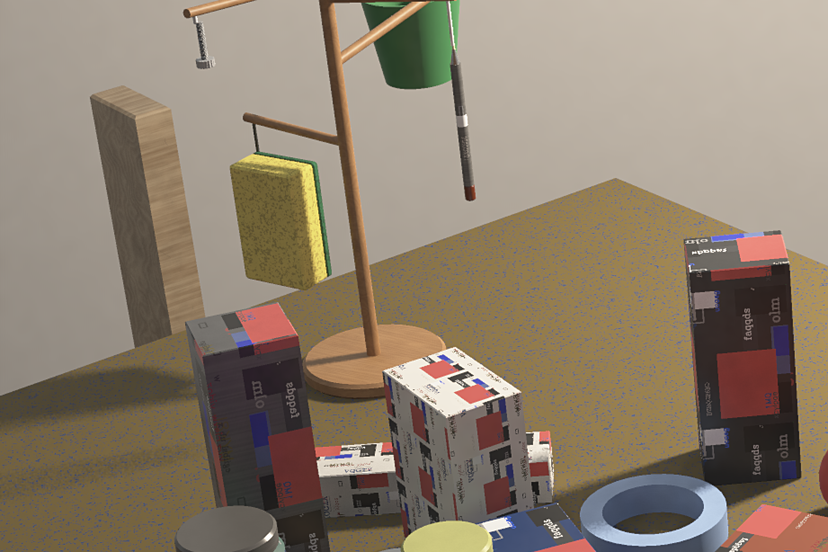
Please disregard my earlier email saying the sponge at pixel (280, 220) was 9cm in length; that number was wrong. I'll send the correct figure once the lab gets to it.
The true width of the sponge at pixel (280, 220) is 8cm.
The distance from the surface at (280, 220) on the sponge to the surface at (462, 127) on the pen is 20cm.
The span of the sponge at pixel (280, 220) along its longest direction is 11cm.
